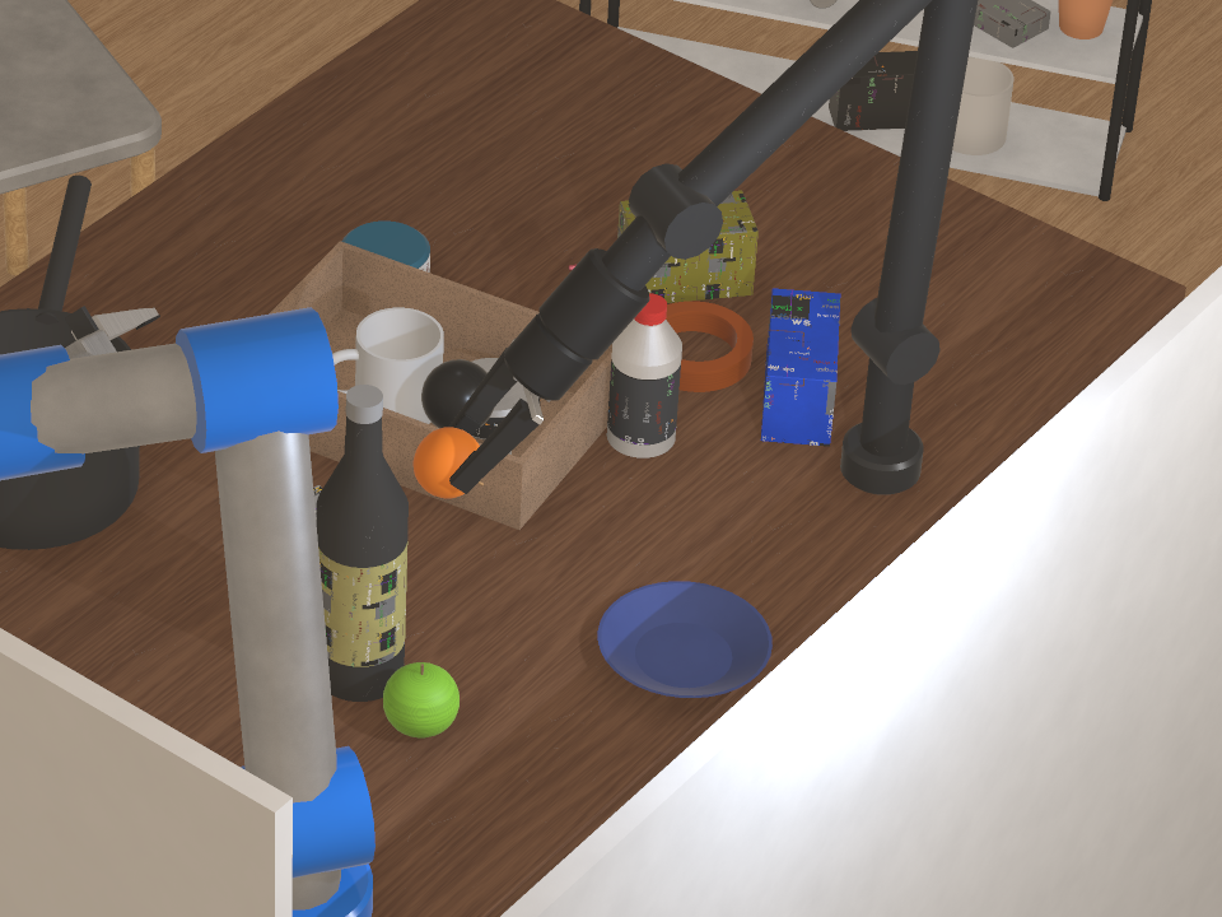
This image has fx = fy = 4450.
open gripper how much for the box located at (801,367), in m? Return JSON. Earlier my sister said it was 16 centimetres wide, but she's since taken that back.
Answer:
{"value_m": 0.06}
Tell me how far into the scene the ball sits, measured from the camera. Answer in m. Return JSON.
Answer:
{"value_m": 3.95}
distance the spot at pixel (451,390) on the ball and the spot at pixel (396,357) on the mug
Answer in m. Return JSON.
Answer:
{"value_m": 0.14}
